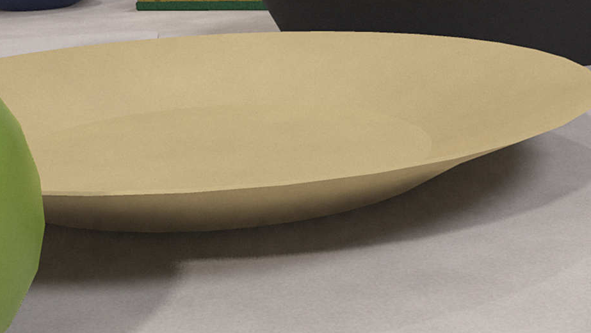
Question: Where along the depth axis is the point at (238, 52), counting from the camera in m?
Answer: about 0.429 metres

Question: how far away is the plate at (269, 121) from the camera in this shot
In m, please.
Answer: about 0.37 metres

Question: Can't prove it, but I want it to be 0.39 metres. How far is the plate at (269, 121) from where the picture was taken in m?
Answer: about 0.37 metres

